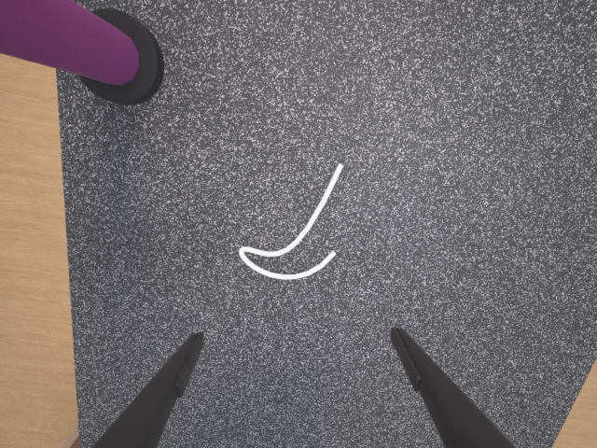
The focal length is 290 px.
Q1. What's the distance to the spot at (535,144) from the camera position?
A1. 35.2 centimetres

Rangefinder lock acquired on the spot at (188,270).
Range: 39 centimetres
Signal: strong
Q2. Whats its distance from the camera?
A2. 39 centimetres

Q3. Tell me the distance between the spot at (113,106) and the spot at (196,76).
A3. 10.3 centimetres

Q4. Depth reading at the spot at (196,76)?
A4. 32.7 centimetres

